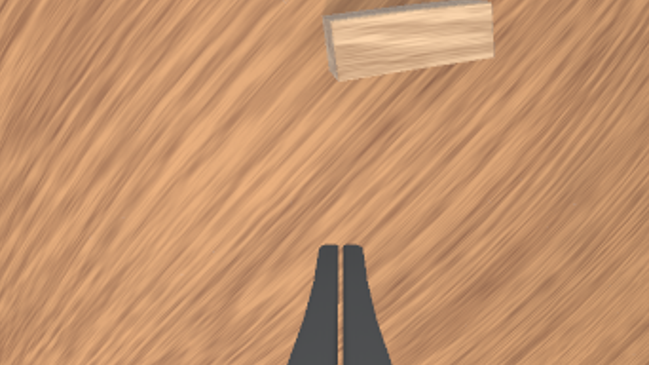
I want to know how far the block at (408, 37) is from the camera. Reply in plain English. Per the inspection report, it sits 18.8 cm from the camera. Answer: 18.8 cm.
